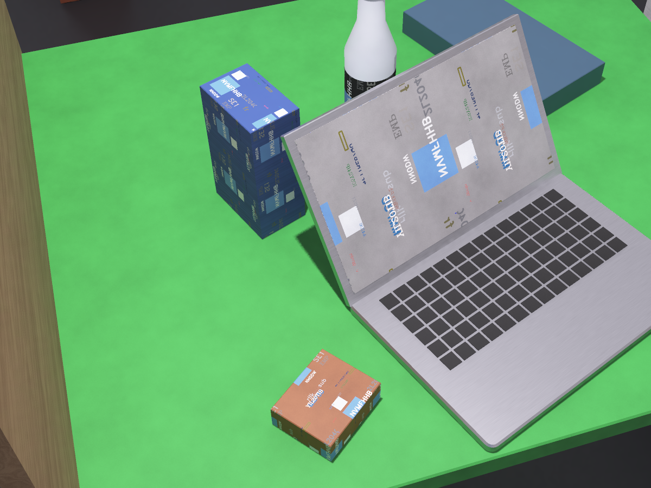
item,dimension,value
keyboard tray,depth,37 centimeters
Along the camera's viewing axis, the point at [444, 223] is 101 centimeters out.
